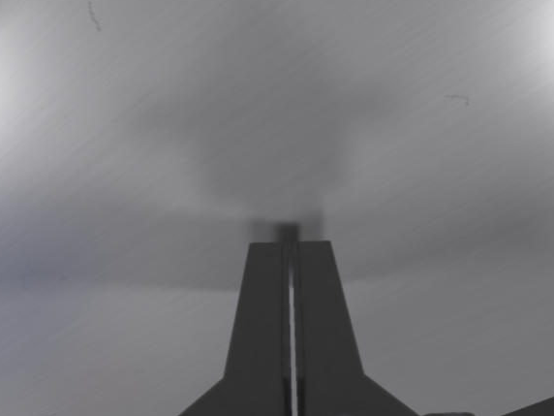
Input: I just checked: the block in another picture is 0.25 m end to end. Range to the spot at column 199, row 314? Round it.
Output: 0.11 m
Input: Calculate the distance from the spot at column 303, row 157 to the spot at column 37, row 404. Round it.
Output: 0.12 m
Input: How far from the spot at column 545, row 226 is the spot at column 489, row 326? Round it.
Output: 0.04 m
